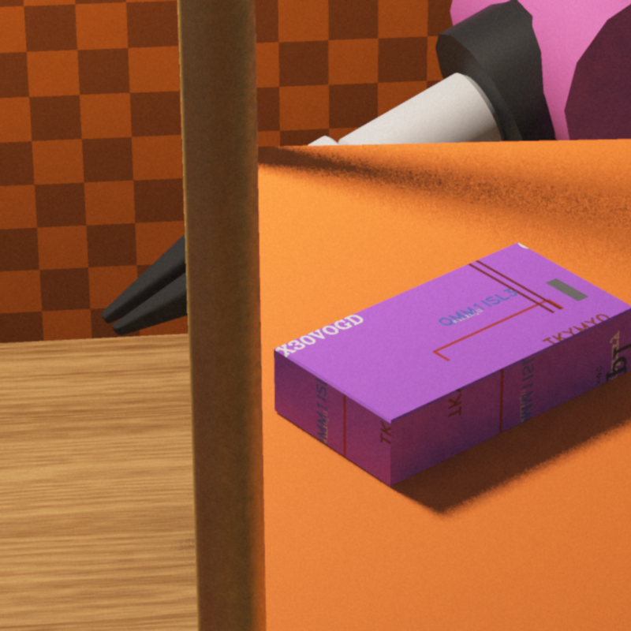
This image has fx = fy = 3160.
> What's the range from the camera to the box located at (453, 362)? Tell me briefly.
I'd say 43.4 inches.
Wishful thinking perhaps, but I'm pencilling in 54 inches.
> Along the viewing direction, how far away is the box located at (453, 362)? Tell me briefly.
Close to 43.4 inches.
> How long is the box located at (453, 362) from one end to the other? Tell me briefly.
around 4.9 inches
